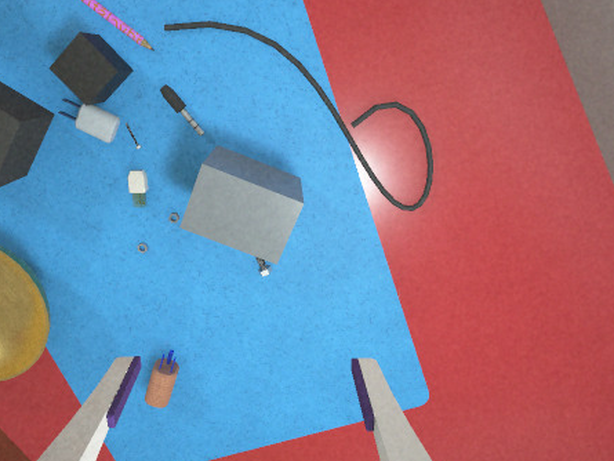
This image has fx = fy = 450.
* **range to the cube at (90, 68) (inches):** 13.9
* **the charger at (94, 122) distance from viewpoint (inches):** 15.5
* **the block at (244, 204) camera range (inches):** 14
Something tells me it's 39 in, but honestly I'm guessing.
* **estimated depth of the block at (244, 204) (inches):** 14
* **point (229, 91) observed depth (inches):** 16
